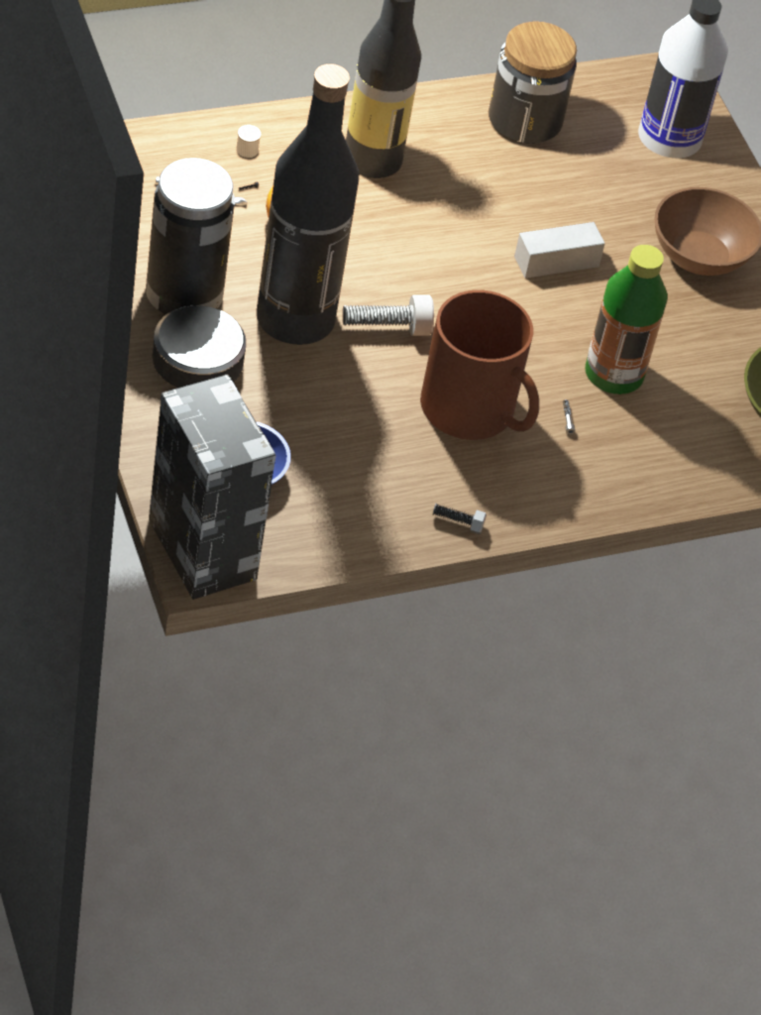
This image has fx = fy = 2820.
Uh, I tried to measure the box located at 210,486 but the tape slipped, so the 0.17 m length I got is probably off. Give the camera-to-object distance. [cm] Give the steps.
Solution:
True span ≈ 19.7 cm
Edge pixels: (201, 596), (223, 376)
Span in pixels = √((223 - 201)² + (596 - 376)²) = 221 px
Depth = focal length · true span / span in pixels = 2820 · 19.7 / 221 = 251.4 cm
